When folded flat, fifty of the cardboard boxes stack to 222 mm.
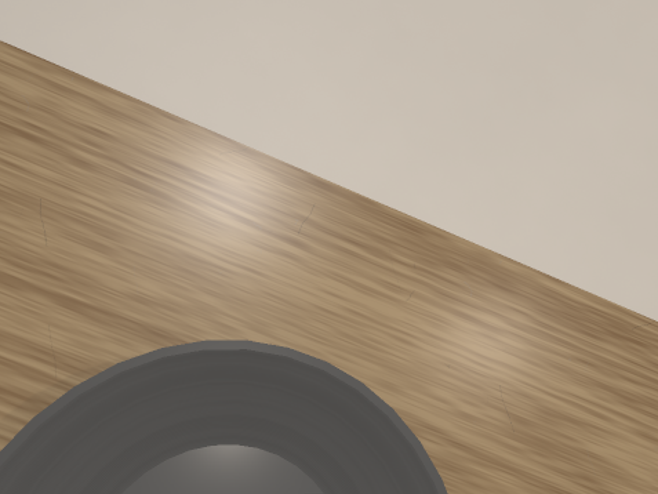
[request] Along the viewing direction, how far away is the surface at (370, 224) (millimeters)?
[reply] The distance from the camera to the surface at (370, 224) is 220 mm.
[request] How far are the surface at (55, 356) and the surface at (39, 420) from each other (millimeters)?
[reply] The vector from the surface at (55, 356) to the surface at (39, 420) has a length of 32 mm.
